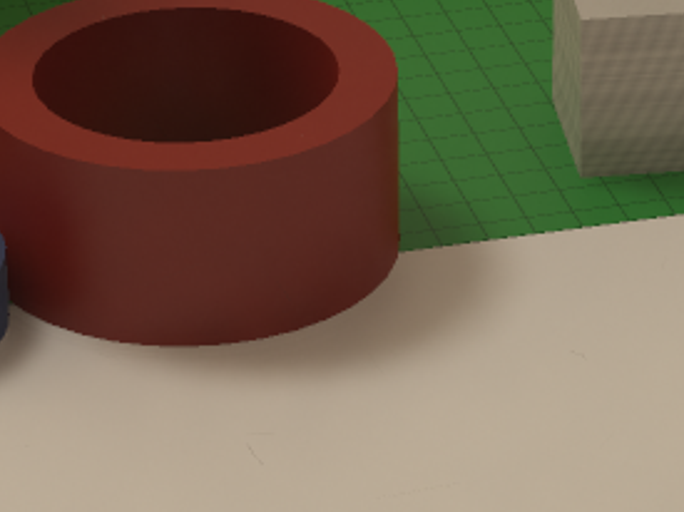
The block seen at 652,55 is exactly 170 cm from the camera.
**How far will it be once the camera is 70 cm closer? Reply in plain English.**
That would be 100 cm.

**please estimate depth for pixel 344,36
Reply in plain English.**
The depth is 167.2 cm.

